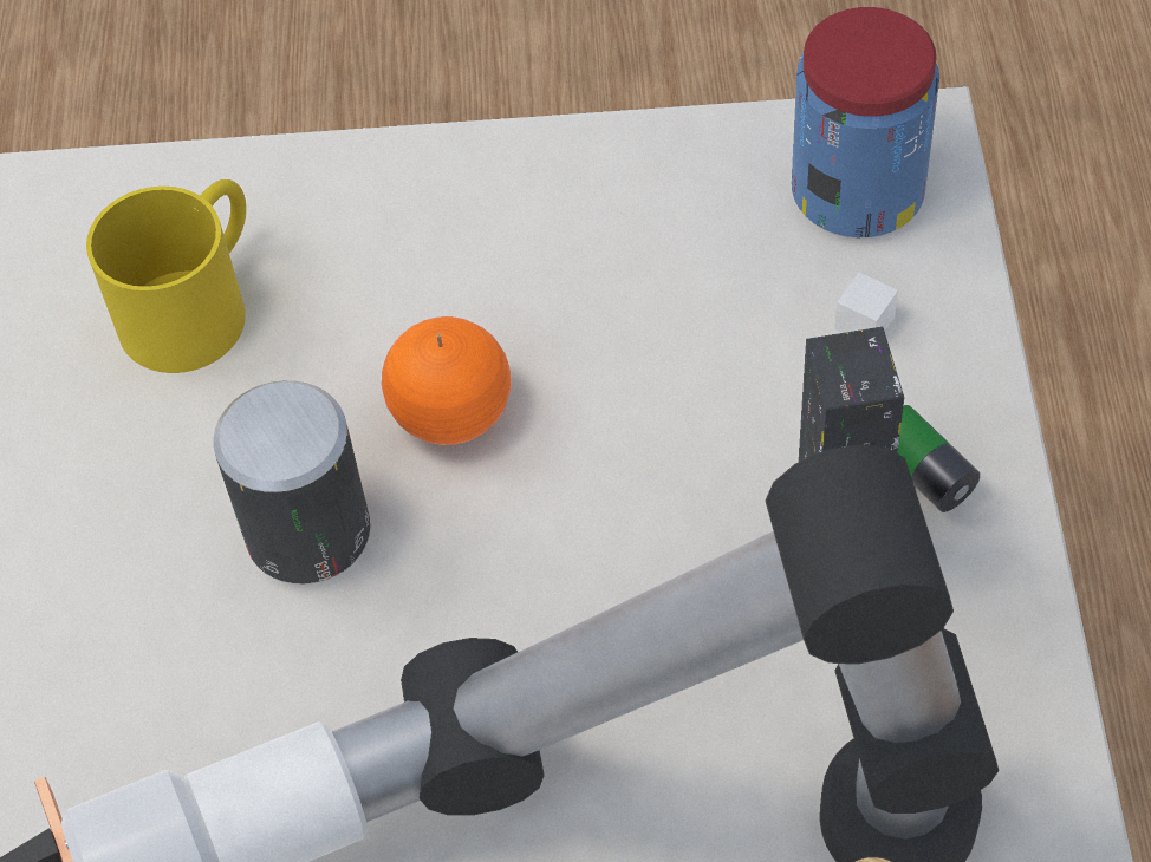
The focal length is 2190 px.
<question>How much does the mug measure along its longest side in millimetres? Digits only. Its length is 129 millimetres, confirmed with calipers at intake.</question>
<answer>129</answer>
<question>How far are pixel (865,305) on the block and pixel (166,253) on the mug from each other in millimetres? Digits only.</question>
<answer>498</answer>
